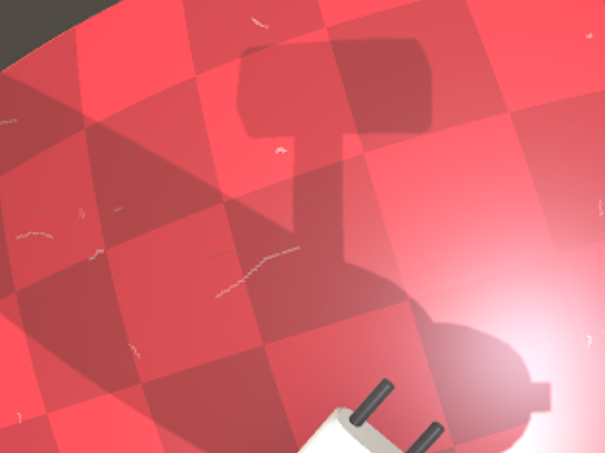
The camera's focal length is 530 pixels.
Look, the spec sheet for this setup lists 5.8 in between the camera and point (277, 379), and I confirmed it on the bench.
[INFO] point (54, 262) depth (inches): 6.7
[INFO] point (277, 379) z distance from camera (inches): 5.8
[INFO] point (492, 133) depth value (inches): 5.6
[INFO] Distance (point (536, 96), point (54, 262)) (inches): 6.3
